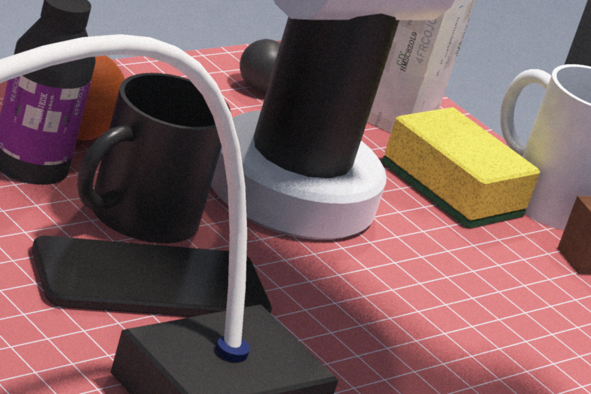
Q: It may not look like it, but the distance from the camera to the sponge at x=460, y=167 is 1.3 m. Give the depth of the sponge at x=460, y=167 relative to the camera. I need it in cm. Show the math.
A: Distance = 130.0 cm, as given
So the depth is 130.0 cm.
